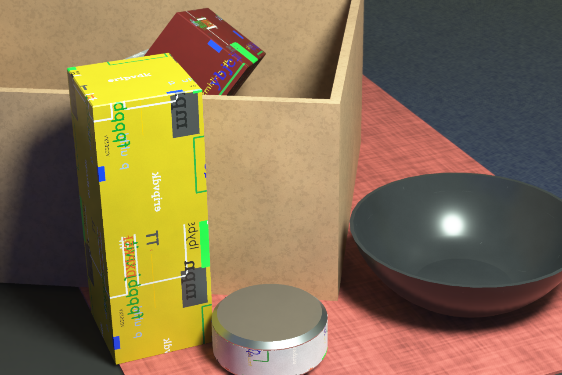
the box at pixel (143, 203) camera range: 83cm
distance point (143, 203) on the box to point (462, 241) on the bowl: 31cm
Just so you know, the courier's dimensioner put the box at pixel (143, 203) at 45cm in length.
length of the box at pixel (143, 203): 45cm
